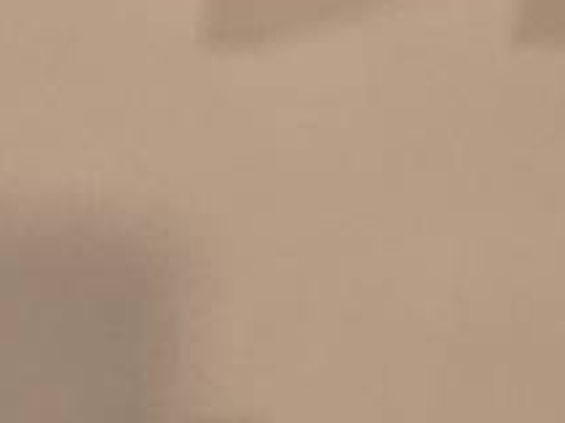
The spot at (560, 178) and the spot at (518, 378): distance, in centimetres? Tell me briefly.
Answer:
roughly 3 cm
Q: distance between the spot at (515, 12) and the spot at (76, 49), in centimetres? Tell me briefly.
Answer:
Looks like 6.2 cm.
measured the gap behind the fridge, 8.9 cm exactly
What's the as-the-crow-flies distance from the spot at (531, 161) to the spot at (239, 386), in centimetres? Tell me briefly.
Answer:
About 5.3 cm.
